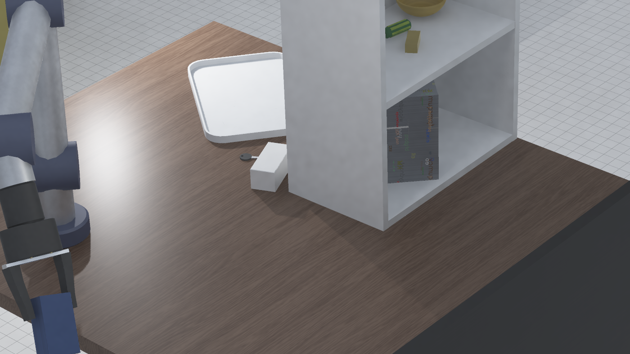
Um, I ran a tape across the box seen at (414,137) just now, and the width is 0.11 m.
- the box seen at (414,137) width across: 0.11 m
